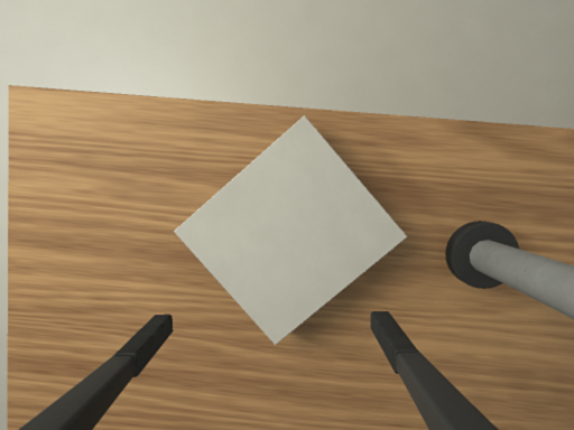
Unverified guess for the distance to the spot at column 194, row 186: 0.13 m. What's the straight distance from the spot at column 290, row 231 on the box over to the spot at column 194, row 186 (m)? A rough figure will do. 0.16 m
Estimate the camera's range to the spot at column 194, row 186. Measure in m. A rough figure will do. 0.47 m
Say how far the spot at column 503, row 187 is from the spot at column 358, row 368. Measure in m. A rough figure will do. 0.32 m
